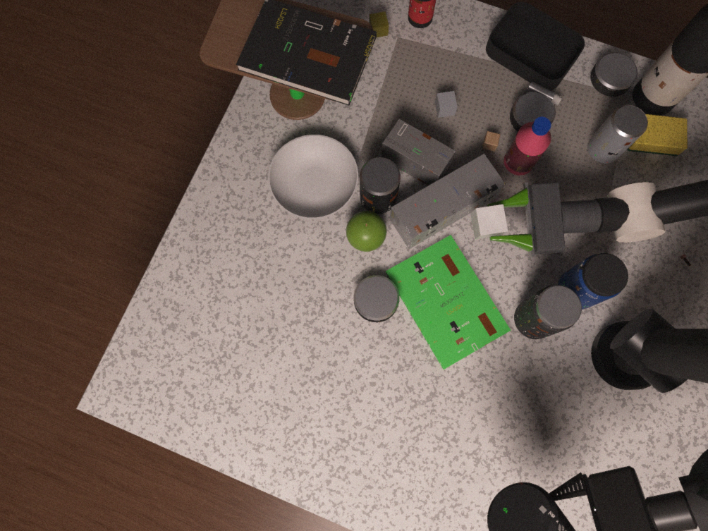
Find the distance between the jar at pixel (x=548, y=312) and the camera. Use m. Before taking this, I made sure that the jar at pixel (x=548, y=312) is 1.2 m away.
1.2 meters
